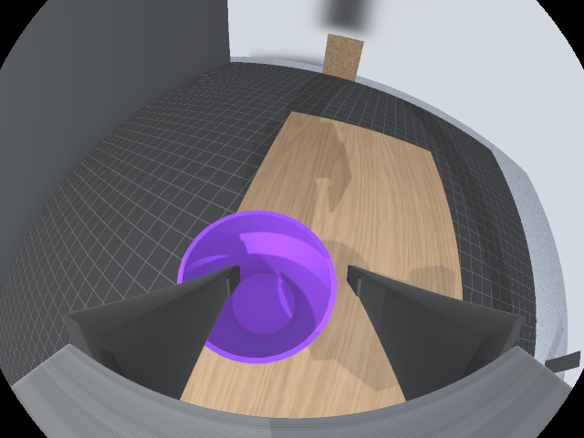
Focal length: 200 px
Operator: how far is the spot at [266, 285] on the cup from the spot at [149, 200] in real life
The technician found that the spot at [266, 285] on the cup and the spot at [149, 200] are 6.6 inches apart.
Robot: 6.6 inches.
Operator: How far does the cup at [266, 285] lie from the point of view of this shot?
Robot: 6 inches.
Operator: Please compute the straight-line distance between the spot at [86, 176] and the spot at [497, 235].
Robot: 26.5 inches.
